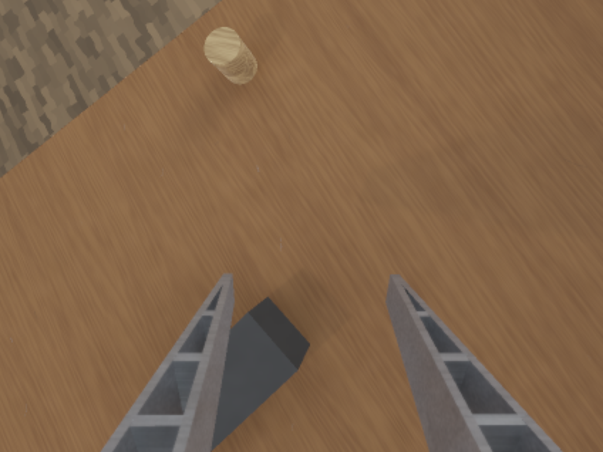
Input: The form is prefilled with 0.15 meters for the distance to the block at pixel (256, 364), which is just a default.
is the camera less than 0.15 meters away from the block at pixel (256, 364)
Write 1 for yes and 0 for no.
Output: 0
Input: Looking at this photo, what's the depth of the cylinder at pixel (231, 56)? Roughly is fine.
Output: approx. 0.18 meters
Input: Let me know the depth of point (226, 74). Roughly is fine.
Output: approx. 0.2 meters
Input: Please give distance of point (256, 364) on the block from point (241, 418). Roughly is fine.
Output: approx. 0.03 meters
